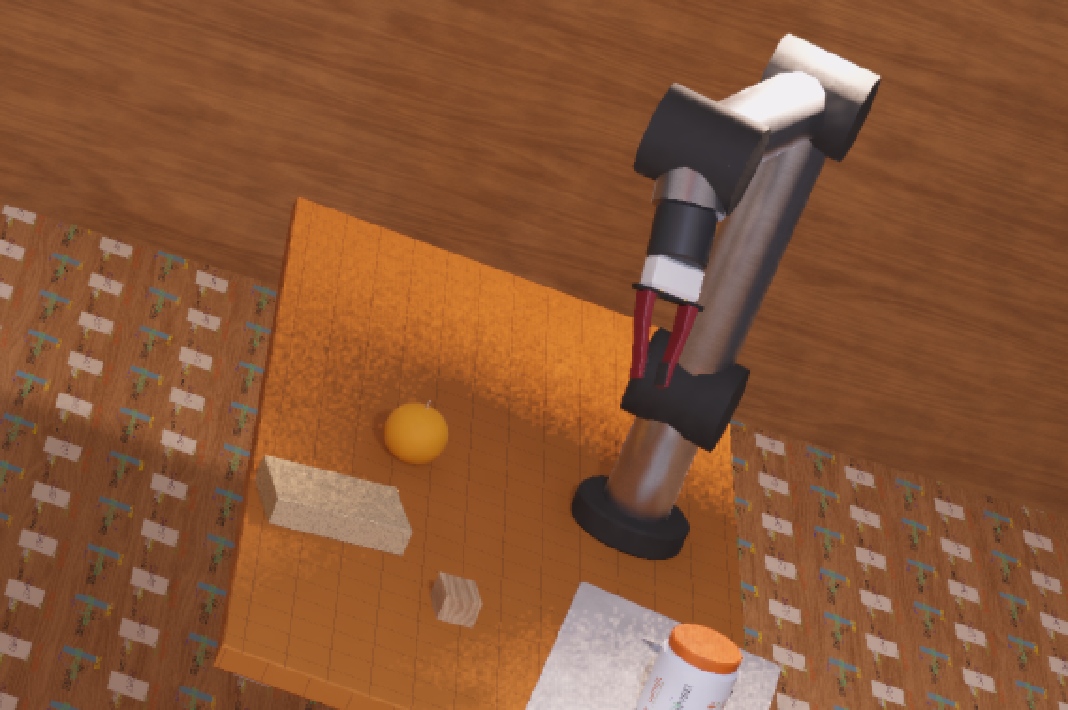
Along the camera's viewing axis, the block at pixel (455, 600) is 509 cm out.
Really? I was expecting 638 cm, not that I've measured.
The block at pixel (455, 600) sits 509 cm from the camera.
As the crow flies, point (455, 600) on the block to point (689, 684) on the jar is 28 cm.
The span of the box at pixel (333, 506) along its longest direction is 18 cm.
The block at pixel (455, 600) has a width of 6 cm.
